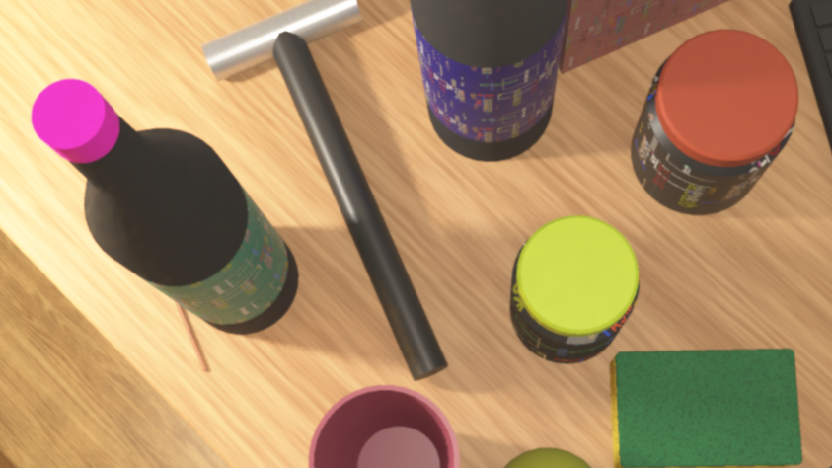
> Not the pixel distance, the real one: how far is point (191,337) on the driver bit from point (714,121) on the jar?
365 mm.
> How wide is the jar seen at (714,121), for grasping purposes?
87 mm.
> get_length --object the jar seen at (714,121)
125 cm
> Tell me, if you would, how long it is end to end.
That 125 cm doesn't fit this picture. I'd estimate 125 mm.
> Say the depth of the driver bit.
710 mm.
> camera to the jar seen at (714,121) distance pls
617 mm.
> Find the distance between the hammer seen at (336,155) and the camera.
708 mm.
